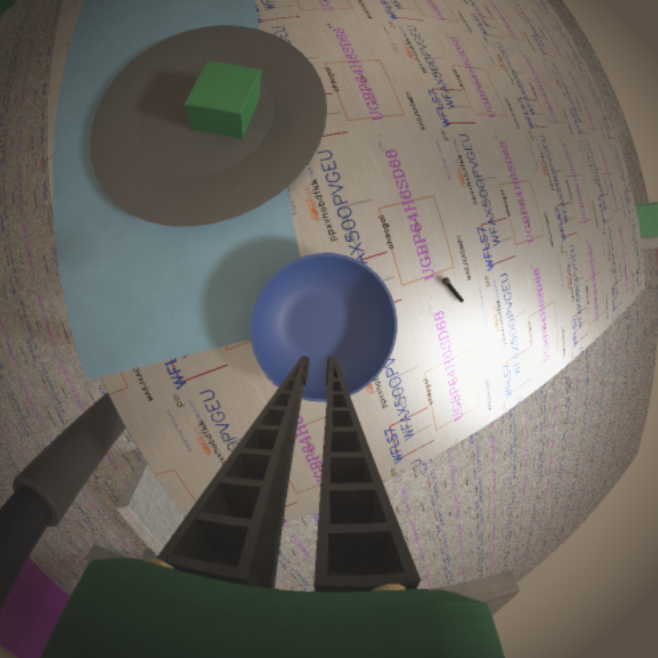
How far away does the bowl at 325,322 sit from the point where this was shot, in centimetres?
30.3
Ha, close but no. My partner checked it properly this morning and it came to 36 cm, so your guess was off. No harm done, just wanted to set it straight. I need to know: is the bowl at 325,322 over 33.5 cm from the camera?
Yes.
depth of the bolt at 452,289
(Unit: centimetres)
39.4
